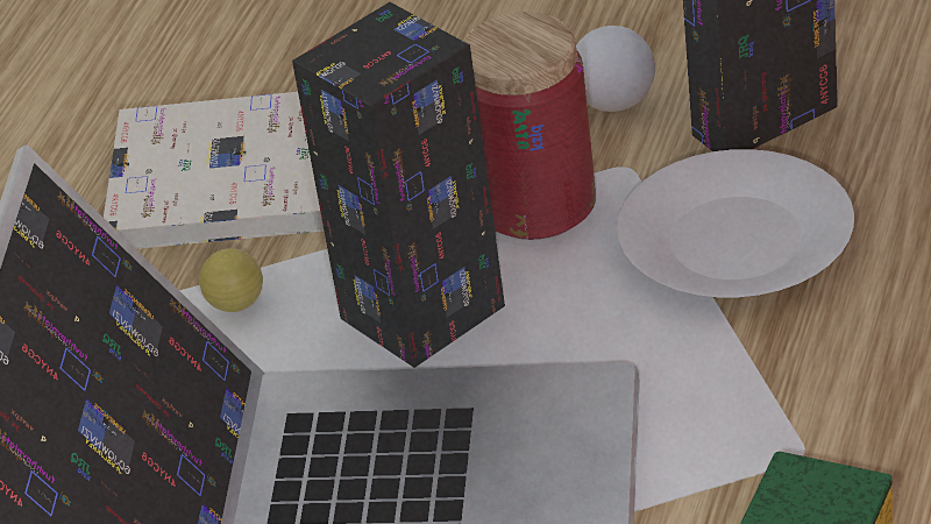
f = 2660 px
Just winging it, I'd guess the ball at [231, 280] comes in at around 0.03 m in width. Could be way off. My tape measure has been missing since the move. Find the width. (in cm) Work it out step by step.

Depth: about 165.2 cm
Edges: (199, 280), (262, 280)
Size in pixels = 262 - 199 = 63 px
Physical size = depth * size in pixels / focal length = 165.2 * 63 / 2660 = 3.9 cm
